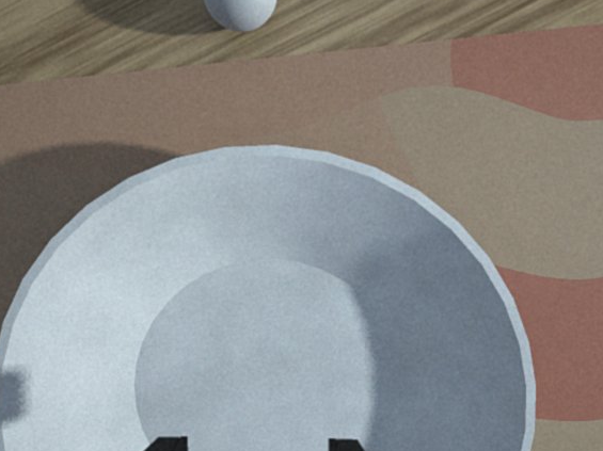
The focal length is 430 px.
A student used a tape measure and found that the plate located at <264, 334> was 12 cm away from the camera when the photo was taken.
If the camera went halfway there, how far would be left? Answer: 6 cm.
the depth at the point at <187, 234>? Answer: ~11.1 cm.
